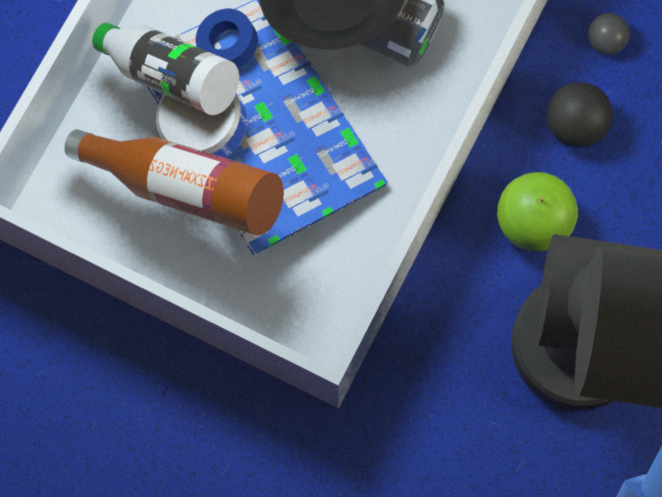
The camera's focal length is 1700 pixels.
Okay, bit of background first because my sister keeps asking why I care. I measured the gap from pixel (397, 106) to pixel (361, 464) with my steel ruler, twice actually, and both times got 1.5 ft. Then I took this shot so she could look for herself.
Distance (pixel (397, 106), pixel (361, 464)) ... 1.5 ft
